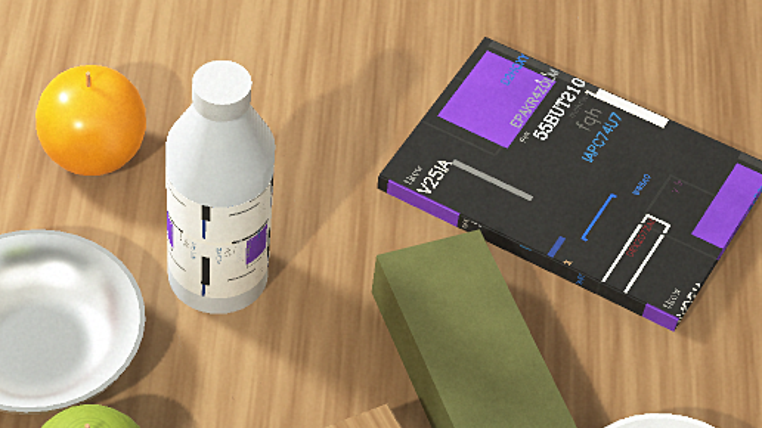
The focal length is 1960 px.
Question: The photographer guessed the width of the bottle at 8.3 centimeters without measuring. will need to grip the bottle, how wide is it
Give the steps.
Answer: Distance ≈ 103.4 cm
Opposite edges: (167, 187), (272, 187)
Size in the image = 272 - 167 = 105 px
Physical size = distance · size in the image / focal length = 103.4 · 105 / 1960 = 5.5 cm
